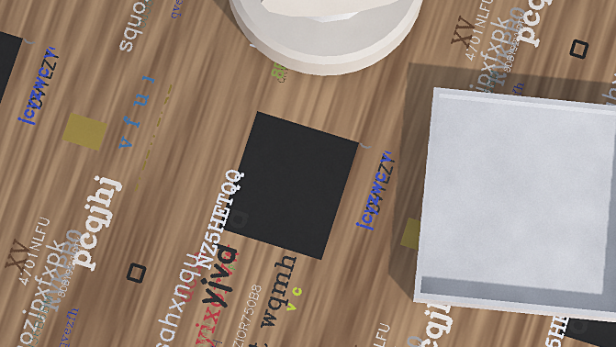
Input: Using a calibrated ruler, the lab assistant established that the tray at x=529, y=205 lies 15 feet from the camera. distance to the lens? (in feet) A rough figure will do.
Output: 15 feet.
